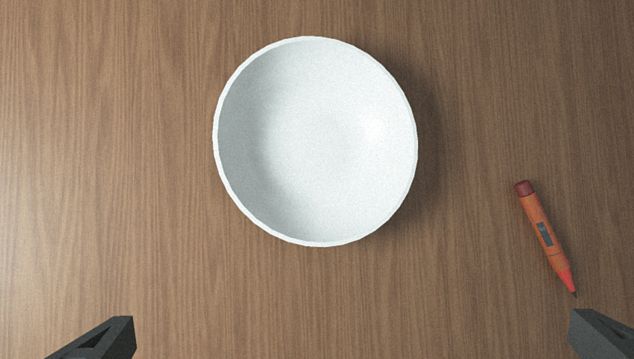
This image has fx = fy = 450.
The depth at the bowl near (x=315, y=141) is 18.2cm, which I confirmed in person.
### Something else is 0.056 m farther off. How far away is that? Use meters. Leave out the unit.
0.238

